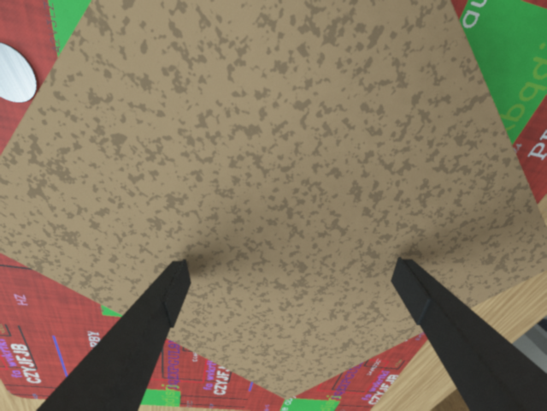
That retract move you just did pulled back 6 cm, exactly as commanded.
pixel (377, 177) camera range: 10.4 cm
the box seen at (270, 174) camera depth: 10.1 cm
